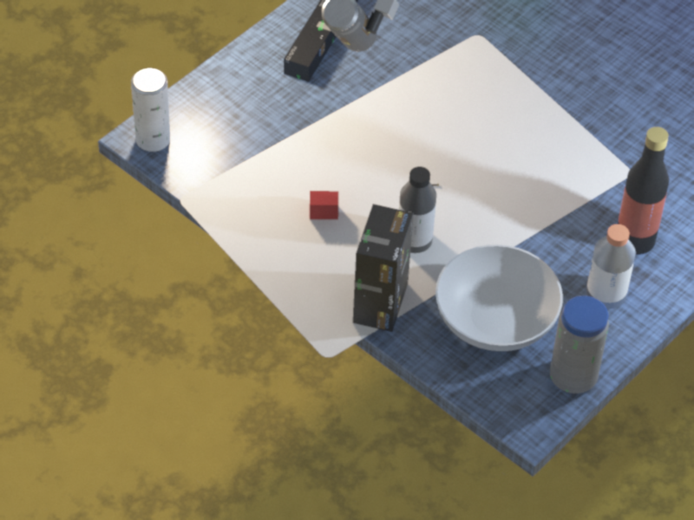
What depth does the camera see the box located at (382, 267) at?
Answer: approx. 9.5 ft
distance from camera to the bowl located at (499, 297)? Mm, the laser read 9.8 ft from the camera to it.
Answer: 9.8 ft
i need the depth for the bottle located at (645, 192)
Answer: approx. 9.6 ft
